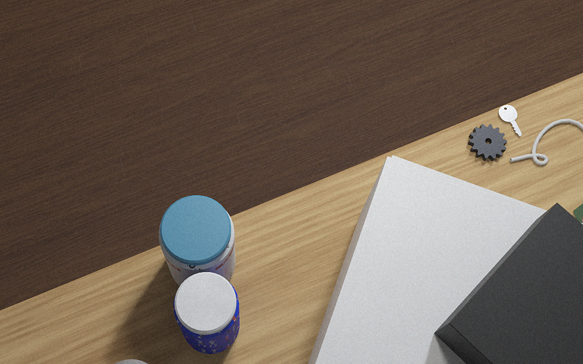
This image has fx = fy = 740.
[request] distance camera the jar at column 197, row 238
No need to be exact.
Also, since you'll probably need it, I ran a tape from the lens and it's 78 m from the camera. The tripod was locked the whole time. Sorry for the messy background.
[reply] Roughly 78 cm. The 78 m figure must have the wrong number or unit.
